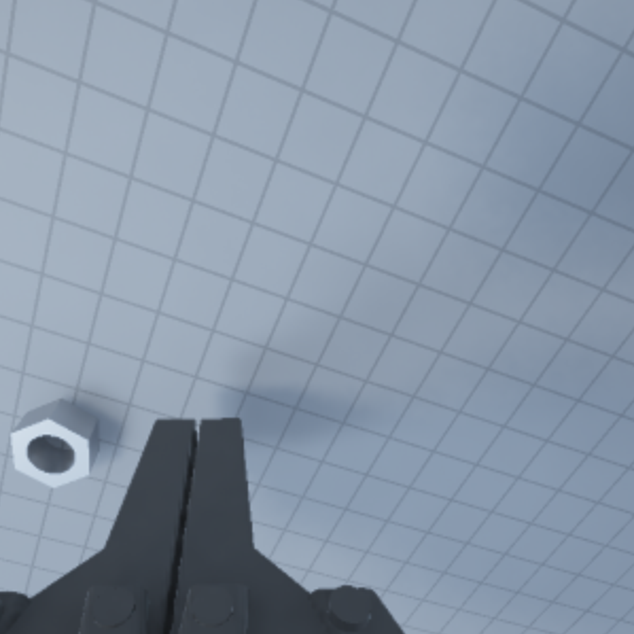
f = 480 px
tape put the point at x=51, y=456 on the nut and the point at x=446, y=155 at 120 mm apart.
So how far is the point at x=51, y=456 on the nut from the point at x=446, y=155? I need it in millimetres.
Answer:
120 mm
